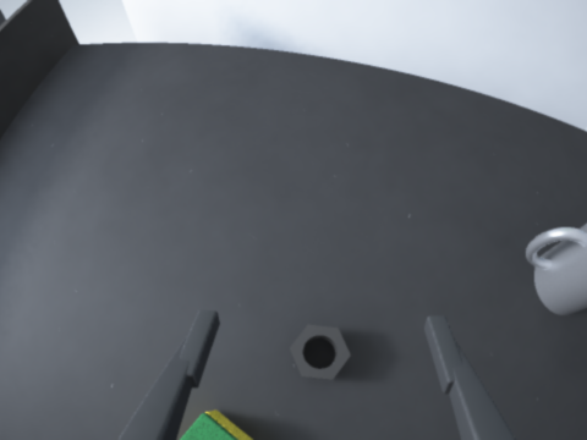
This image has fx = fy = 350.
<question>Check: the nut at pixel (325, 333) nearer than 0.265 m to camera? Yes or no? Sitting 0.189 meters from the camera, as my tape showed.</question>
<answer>yes</answer>
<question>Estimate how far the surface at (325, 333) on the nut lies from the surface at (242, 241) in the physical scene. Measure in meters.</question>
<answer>0.084</answer>
